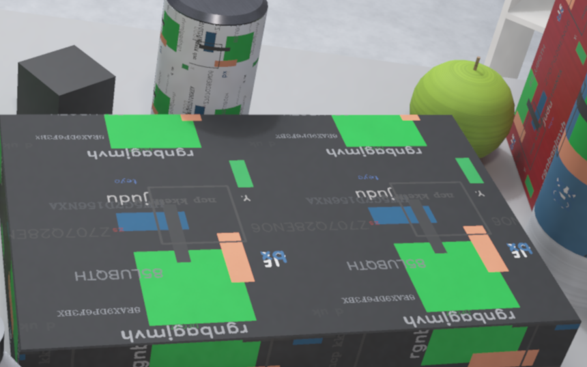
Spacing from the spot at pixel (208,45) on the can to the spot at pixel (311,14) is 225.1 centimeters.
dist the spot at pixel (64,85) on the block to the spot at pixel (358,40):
214.8 centimeters
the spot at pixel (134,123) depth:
94.7 centimeters
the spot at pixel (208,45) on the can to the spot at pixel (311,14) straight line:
225.1 centimeters
